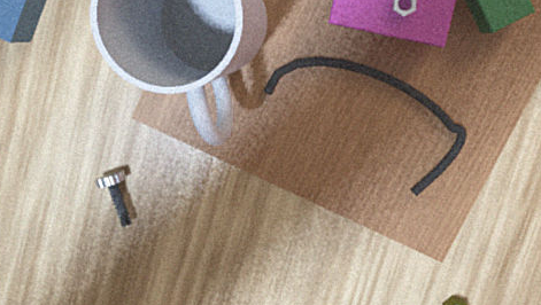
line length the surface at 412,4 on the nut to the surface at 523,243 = 19 centimeters.
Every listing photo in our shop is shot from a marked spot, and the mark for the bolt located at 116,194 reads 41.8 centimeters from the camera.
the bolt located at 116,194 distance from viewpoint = 41.8 centimeters.
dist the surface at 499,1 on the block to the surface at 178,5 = 21.3 centimeters.
